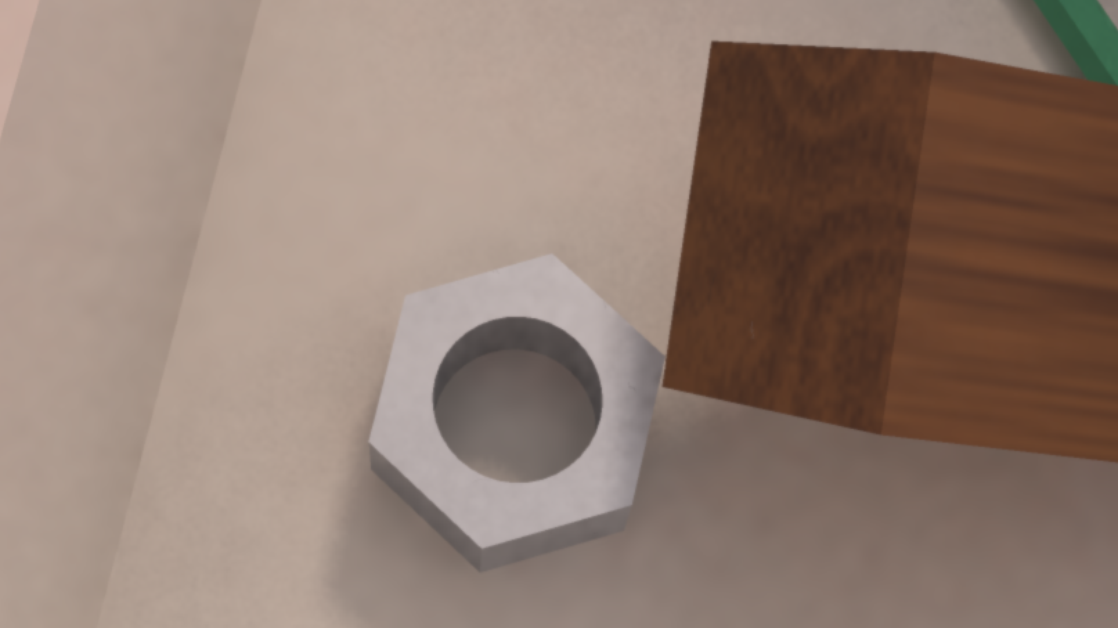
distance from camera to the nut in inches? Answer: It's 19.1 inches away.
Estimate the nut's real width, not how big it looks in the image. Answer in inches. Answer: 1.5 inches, roughly.
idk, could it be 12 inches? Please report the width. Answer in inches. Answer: Roughly 1.5 inches.
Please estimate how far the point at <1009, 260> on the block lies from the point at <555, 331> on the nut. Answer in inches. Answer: I get 3.2 inches.
